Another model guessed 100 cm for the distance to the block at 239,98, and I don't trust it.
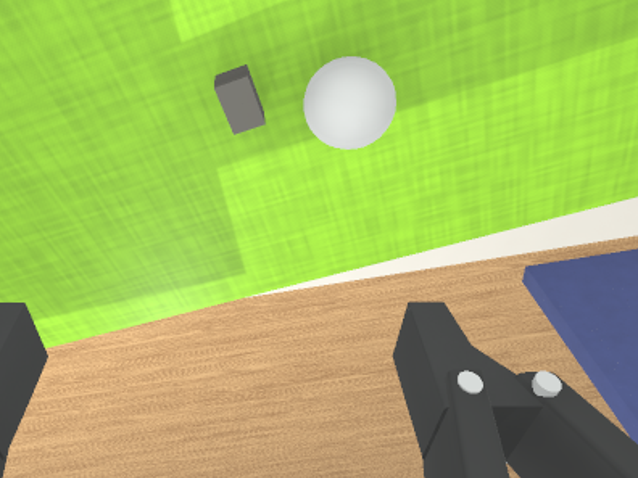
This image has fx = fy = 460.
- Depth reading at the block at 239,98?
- 24.6 cm
